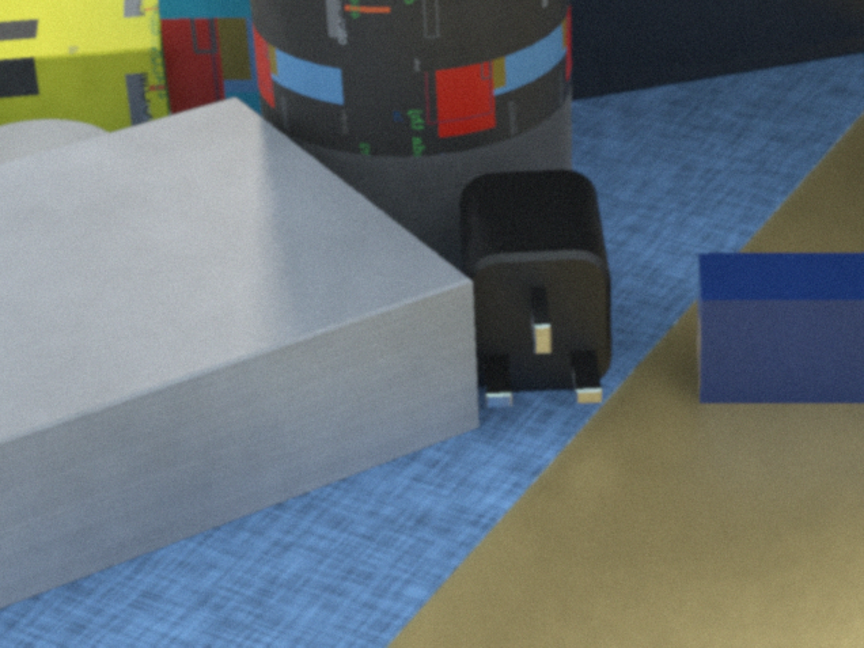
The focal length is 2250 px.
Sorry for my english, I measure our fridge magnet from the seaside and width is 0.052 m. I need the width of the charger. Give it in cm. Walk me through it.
Depth ≈ 55.5 cm
Edge pixels: (472, 291), (611, 284)
Size in the image = √((611 - 472)² + (291 - 284)²) = 139 px
Real size = depth · size in the image / focal length = 55.5 · 139 / 2250 = 3.4 cm
